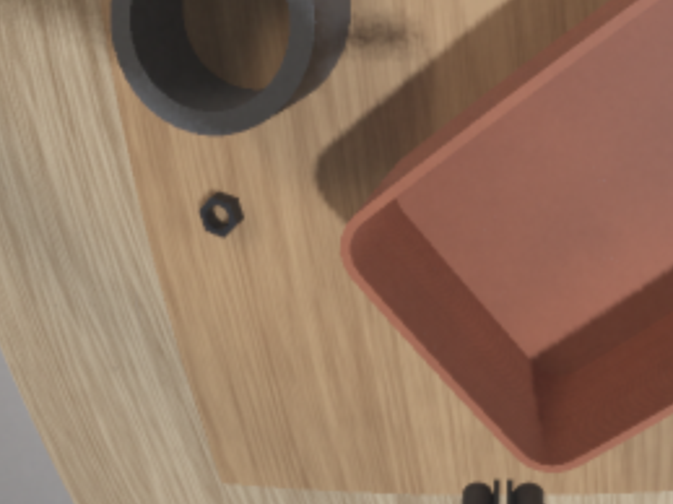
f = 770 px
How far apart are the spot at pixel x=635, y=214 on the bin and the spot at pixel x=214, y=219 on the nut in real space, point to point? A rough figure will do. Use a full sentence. The straight-line distance between the spot at pixel x=635, y=214 on the bin and the spot at pixel x=214, y=219 on the nut is 21 cm.
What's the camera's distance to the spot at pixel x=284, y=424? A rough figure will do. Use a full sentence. Seen from the camera, the spot at pixel x=284, y=424 lies at a depth of 44 cm.
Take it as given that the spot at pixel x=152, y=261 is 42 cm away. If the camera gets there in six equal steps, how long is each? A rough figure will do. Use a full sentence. That would be 7 cm.
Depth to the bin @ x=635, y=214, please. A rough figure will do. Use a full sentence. In camera coordinates, the bin @ x=635, y=214 has a depth of 32 cm.
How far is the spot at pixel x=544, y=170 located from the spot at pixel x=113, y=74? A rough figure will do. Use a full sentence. The distance from the spot at pixel x=544, y=170 to the spot at pixel x=113, y=74 is 22 cm.
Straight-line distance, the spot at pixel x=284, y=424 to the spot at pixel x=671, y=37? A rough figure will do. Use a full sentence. The distance from the spot at pixel x=284, y=424 to the spot at pixel x=671, y=37 is 29 cm.
